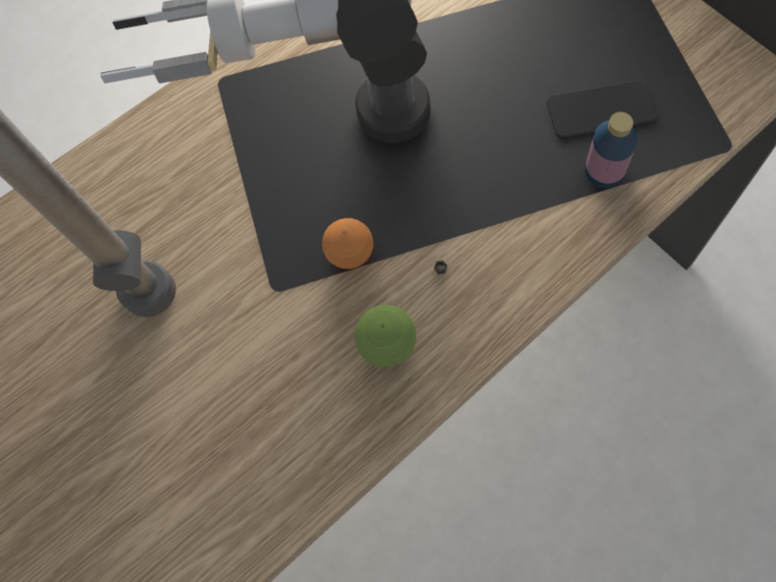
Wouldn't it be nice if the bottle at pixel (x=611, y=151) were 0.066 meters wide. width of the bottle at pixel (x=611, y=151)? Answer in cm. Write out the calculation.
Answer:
Distance from the camera ≈ 104.6 cm
Edge pixels: (592, 142), (631, 157)
Size in the image = sqrt((631 - 592)^2 + (157 - 142)^2) = 42 px
Focal length ≈ 790 px
Physical size = distance from the camera * size in the image / focal length = 104.6 * 42 / 790 = 5.6 cm
